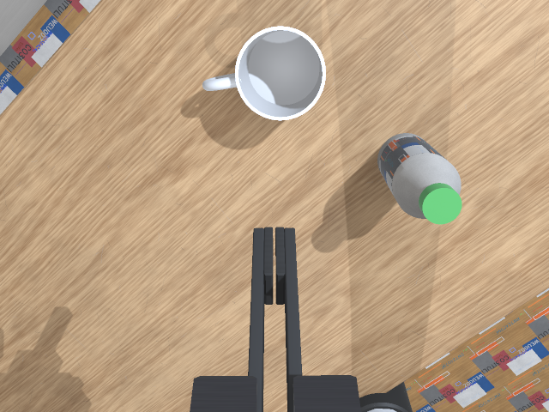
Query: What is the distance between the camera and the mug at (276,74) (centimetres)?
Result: 48.7
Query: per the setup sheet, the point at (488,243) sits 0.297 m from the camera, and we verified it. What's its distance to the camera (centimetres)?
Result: 29.7
